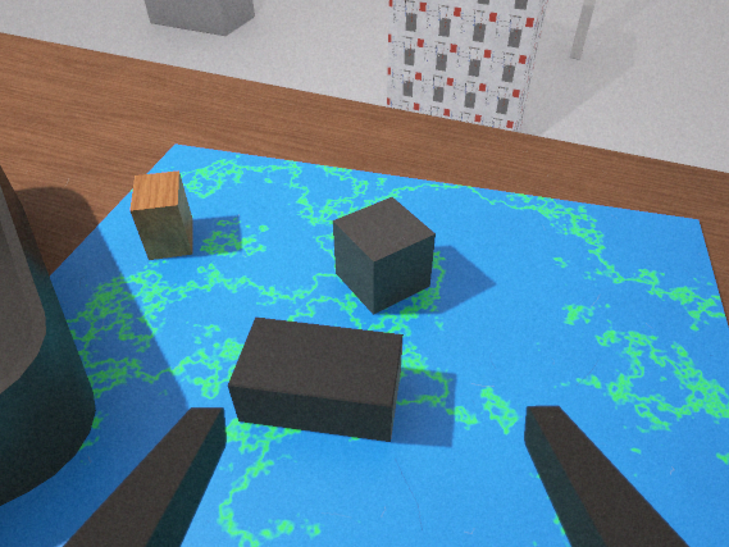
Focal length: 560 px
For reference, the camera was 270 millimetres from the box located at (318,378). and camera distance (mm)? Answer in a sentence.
The depth is 270 millimetres.
